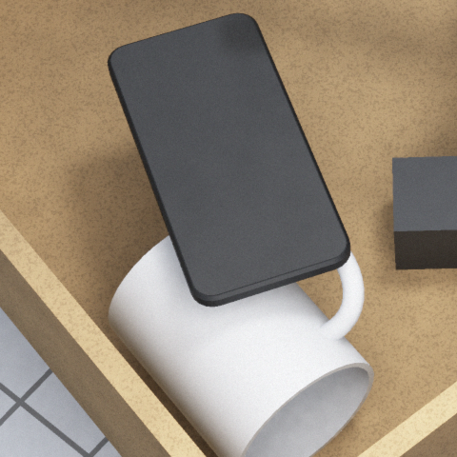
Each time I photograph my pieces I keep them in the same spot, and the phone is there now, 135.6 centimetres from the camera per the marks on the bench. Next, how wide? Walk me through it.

Depth = 135.6 cm (as stated)
Edges: (151, 185), (301, 130)
Apparent size = √((301 - 151)² + (185 - 130)²) = 160 px
Focal length ≈ 2230 px
Real size = depth × apparent size / focal length = 135.6 × 160 / 2230 = 9.7 cm
